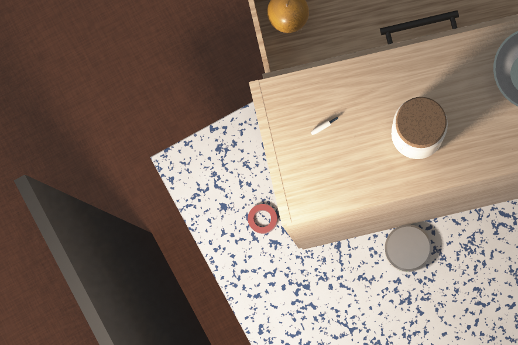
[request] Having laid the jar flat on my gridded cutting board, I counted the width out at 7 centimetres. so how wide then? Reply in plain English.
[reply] 7 centimetres, going by the figure you gave.
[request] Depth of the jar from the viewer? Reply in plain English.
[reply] Depth: 143 centimetres.
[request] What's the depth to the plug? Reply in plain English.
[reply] 151 centimetres from the camera.
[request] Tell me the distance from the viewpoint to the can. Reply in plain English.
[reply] The camera is 192 centimetres from the can.
